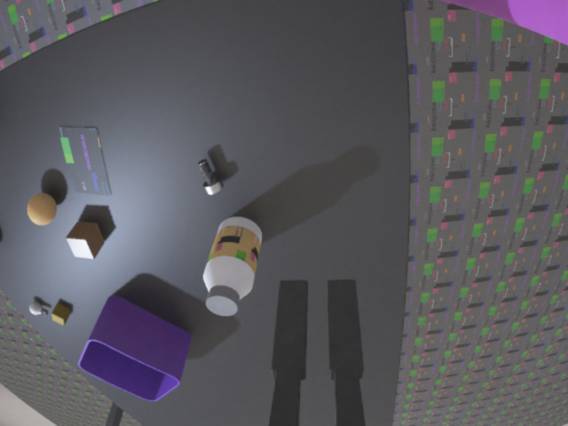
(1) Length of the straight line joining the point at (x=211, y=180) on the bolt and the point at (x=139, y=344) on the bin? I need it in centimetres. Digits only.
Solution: 29.2
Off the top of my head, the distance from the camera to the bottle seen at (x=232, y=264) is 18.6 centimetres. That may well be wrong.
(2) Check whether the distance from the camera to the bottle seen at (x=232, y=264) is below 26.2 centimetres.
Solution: no
